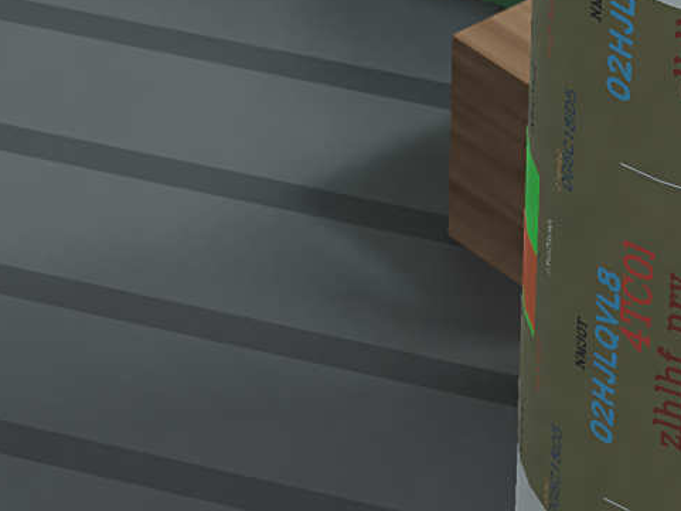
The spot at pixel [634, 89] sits 486 millimetres from the camera.
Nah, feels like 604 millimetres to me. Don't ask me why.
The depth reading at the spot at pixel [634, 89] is 486 millimetres.
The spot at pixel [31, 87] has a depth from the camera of 648 millimetres.
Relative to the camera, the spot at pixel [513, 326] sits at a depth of 597 millimetres.
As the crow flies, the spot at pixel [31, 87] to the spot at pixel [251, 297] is 68 millimetres.
